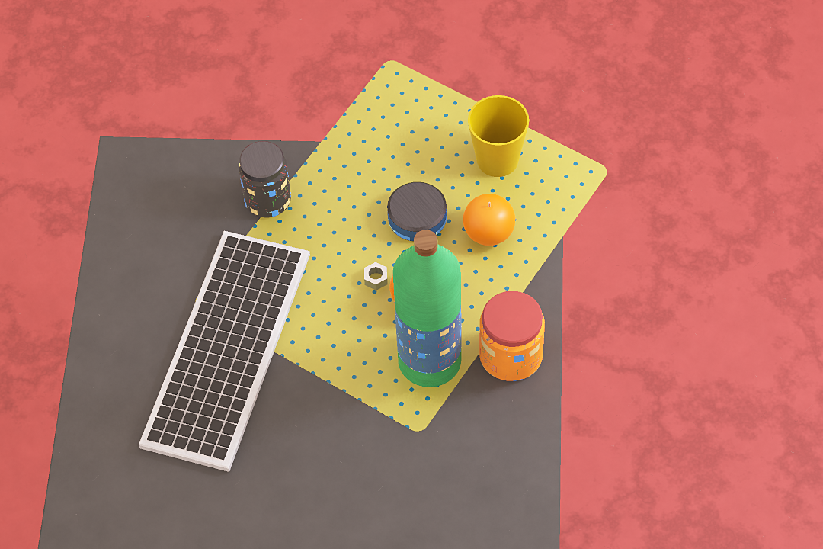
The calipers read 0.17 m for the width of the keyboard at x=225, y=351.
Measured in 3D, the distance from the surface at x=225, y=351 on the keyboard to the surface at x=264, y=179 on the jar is 0.33 m.
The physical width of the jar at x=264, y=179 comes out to 0.09 m.
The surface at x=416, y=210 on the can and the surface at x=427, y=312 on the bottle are 0.42 m apart.
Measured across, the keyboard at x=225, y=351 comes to 0.17 m.
